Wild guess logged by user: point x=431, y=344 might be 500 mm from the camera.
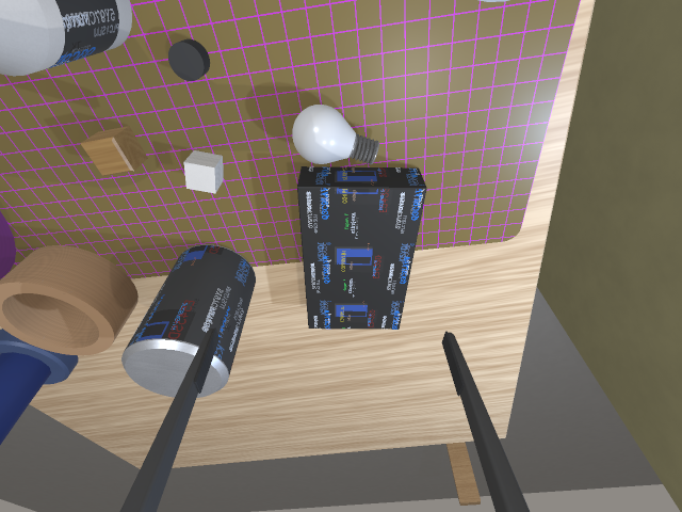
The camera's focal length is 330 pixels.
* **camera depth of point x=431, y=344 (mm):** 400
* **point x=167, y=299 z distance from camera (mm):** 247
